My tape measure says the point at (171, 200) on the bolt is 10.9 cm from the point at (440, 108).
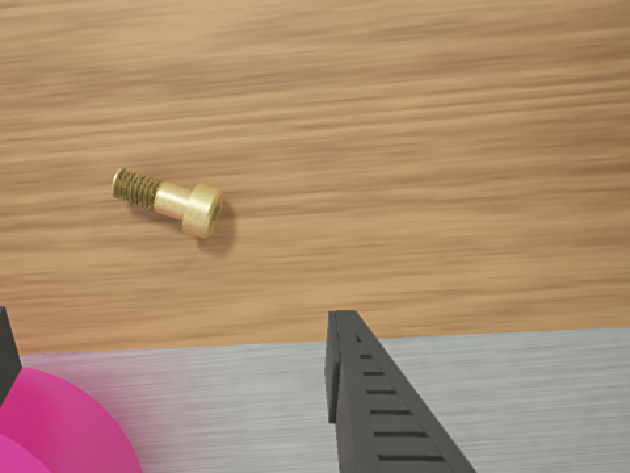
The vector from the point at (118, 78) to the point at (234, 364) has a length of 12.6 cm.
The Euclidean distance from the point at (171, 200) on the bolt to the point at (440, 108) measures 10.9 cm.
